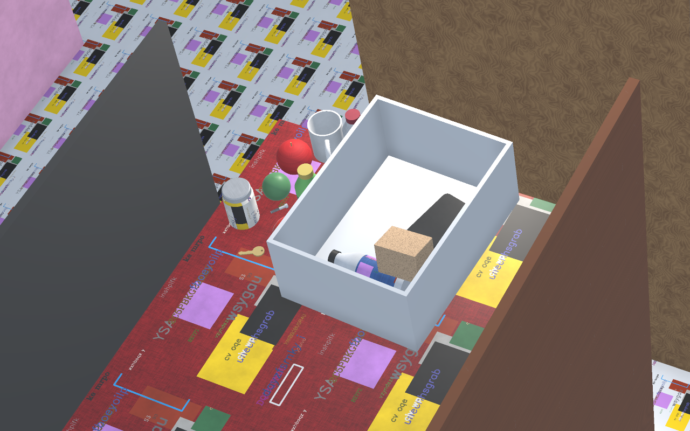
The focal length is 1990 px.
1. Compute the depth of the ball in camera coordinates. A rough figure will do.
3.9 metres
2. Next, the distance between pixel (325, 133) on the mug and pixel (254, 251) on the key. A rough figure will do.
0.3 metres
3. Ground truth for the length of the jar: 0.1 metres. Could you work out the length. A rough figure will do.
0.1 metres
